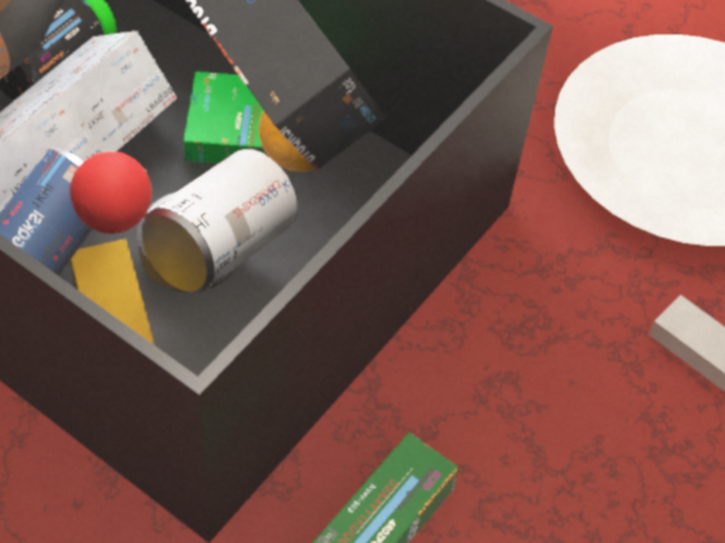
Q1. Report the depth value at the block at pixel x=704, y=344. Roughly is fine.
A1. Roughly 111 centimetres from the viewpoint.

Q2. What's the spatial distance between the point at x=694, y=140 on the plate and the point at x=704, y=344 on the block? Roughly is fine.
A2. It's about 23 centimetres.

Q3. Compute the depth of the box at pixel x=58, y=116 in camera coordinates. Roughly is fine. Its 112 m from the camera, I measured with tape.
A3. 112 m can't be right. It looks like about 112 centimetres.

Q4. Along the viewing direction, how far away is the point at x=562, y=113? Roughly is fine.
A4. About 124 centimetres.

